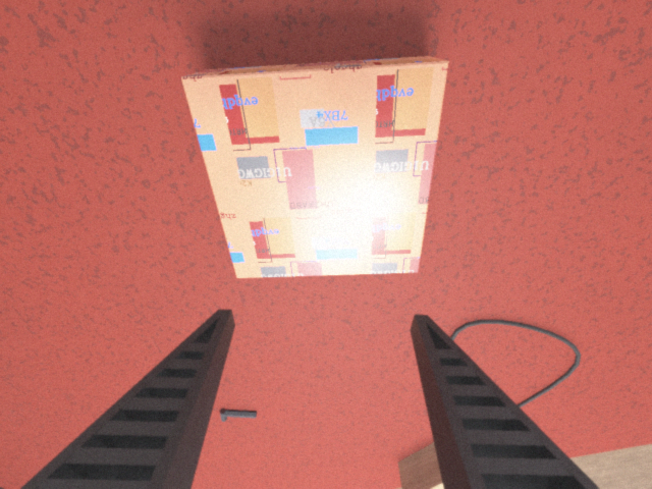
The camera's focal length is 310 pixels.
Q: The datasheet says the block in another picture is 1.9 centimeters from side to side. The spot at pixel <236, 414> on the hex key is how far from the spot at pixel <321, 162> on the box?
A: I get 33.3 centimeters.
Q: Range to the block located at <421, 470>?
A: I'd estimate 40.7 centimeters.
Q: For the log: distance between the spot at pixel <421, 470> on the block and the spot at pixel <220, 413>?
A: roughly 27 centimeters
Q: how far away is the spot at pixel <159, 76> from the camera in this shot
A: 17.4 centimeters from the camera.
